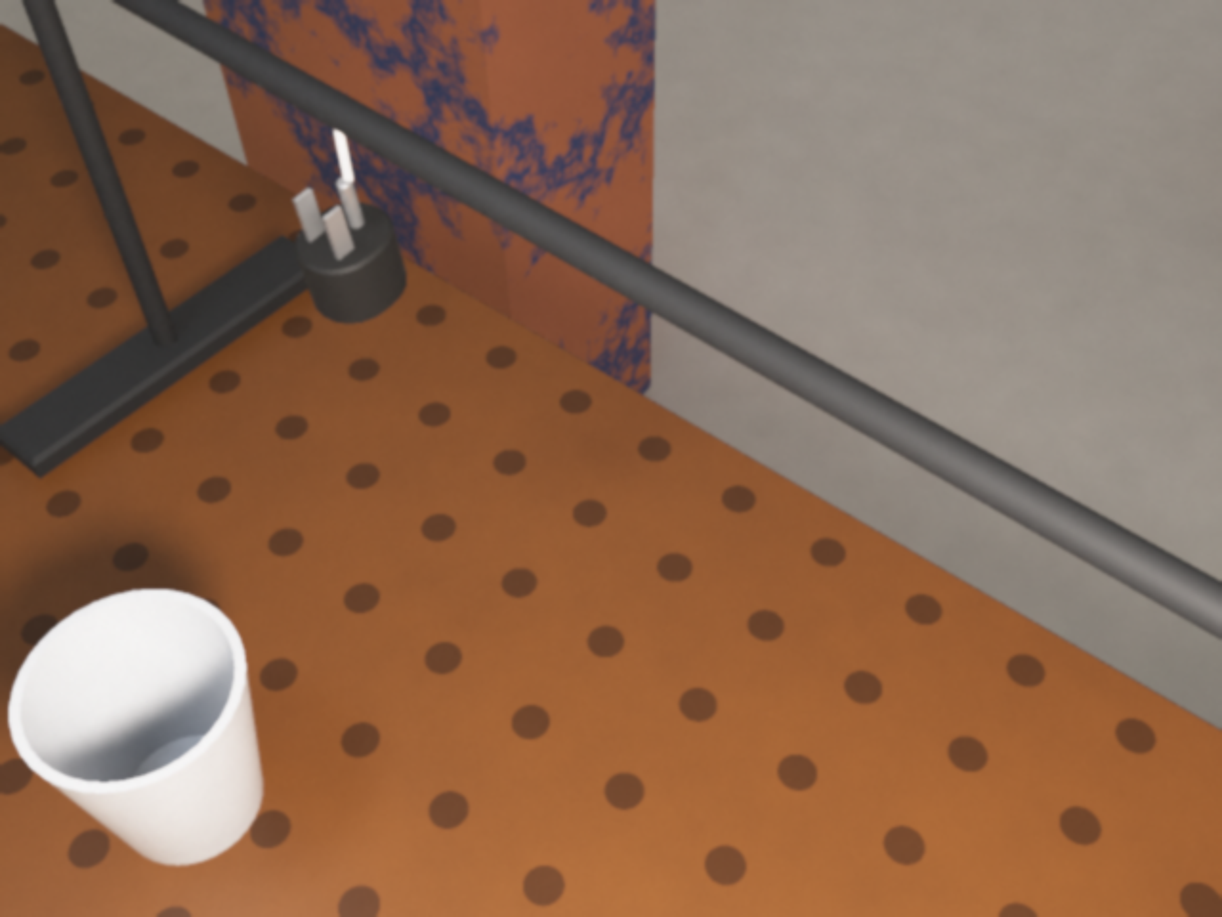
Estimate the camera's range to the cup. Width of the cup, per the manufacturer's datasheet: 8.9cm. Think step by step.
Physical size = 8.9 cm (given)
Edge pixels: (52, 632), (261, 797)
Apparent size = sqrt((261 - 52)^2 + (797 - 632)^2) = 266 px
Focal length ≈ 1360 px
Distance from the camera = focal length * physical size / apparent size = 1360 * 8.9 / 266 = 45.5 cm
